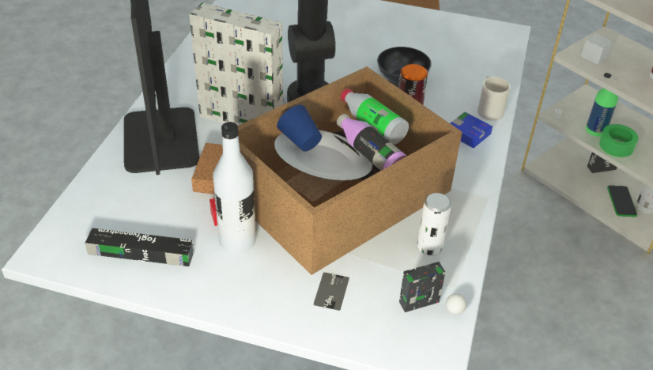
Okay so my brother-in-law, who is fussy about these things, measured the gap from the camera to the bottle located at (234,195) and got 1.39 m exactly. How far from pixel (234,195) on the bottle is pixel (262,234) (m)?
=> Roughly 0.17 m.
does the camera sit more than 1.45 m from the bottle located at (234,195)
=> No.
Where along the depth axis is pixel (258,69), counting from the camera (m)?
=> Roughly 1.64 m.
